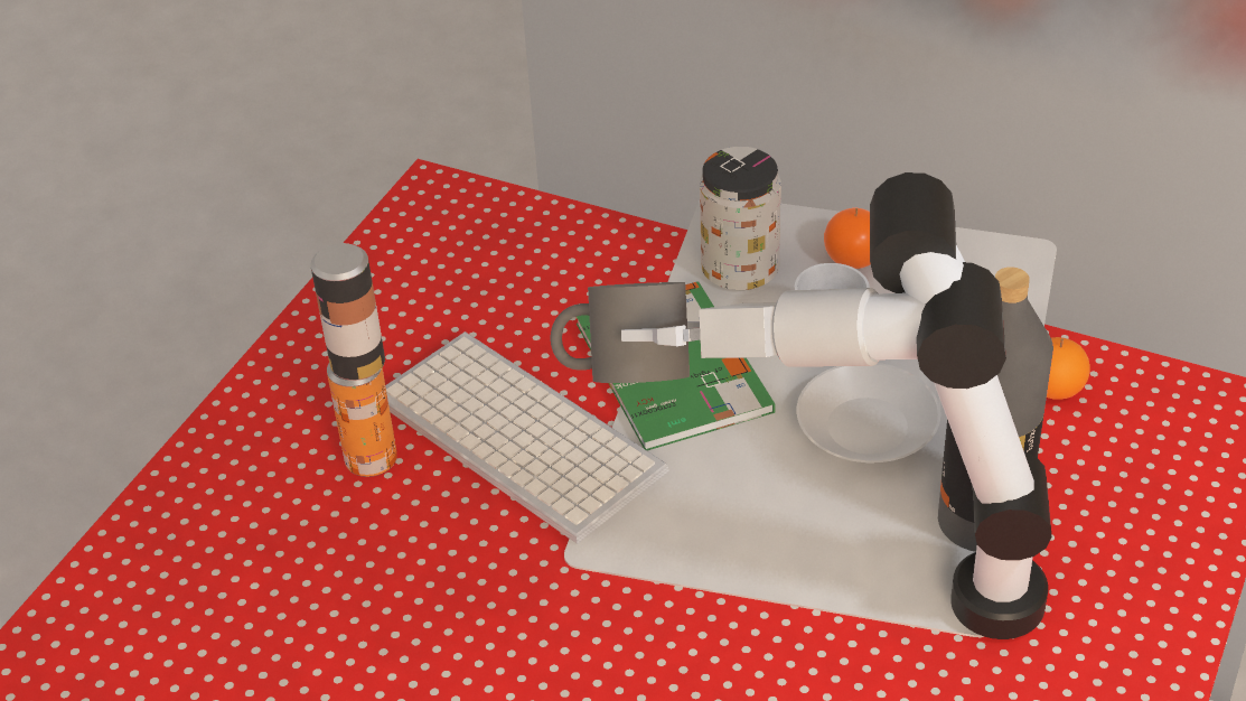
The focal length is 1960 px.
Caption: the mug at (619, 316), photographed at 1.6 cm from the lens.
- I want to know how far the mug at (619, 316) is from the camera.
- Roughly 1.6 m. The 1.6 cm figure must have the wrong number or unit.
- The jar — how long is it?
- 0.16 m
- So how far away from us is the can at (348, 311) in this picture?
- 1.82 m
